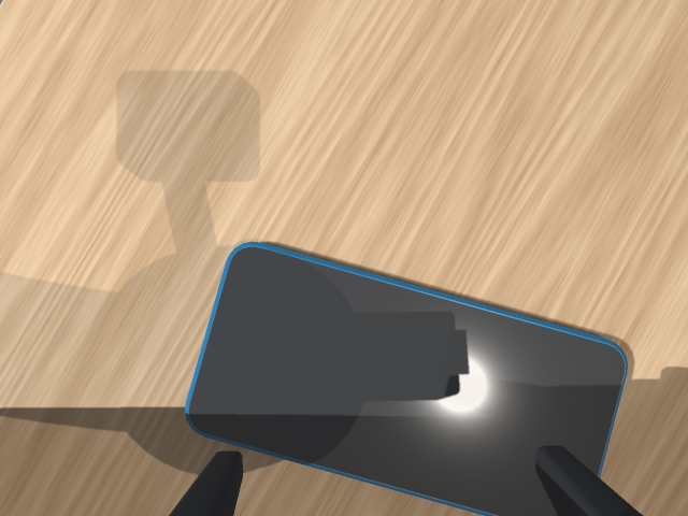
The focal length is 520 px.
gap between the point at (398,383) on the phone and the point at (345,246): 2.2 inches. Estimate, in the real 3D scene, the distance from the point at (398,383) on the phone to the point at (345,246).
2.2 inches

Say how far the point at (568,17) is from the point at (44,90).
8.3 inches

